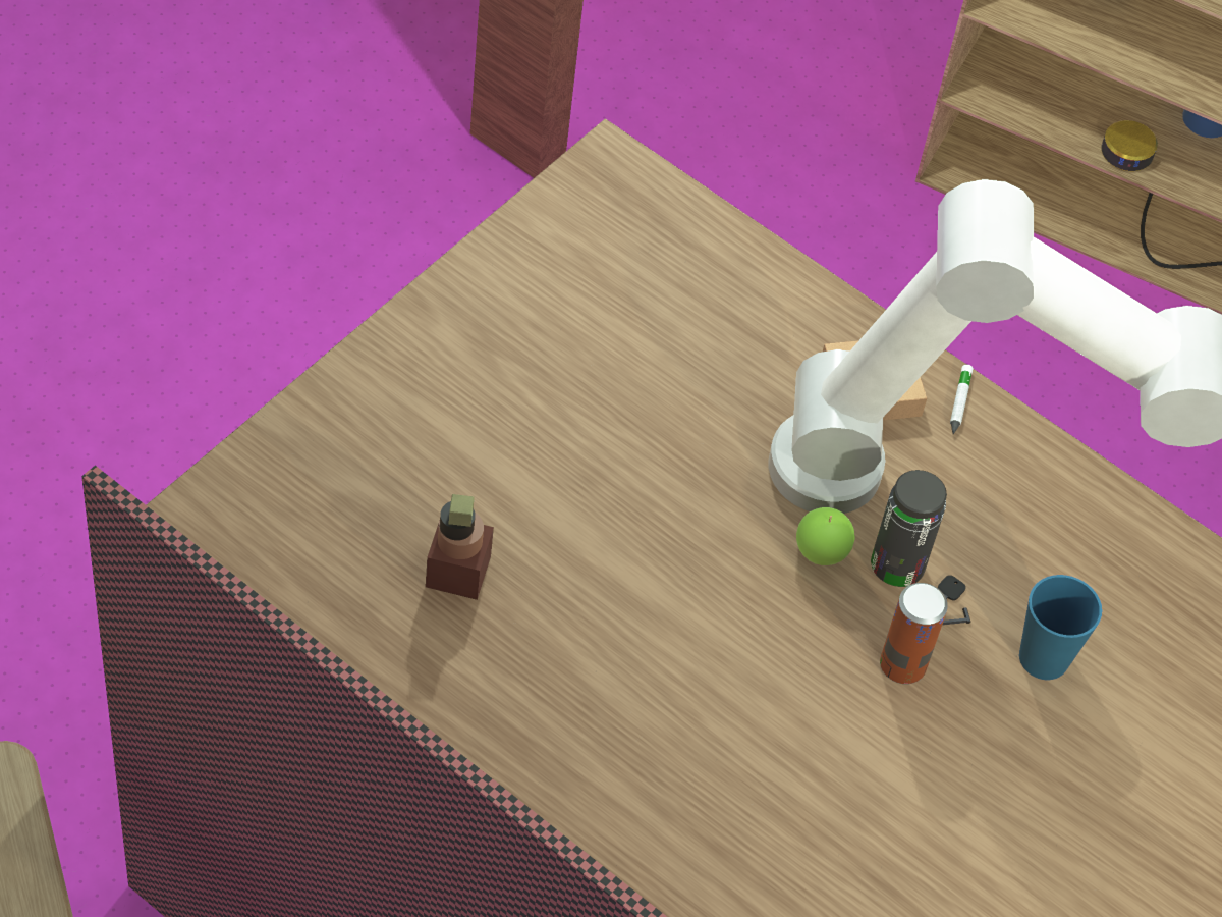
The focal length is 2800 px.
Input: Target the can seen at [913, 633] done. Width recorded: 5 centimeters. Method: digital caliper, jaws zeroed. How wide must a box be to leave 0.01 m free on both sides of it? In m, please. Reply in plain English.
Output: It works out to 0.07 m.
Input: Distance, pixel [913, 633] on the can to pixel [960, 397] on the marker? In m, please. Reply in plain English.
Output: 0.4 m
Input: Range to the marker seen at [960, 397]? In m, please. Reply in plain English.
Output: The depth is 3.23 m.
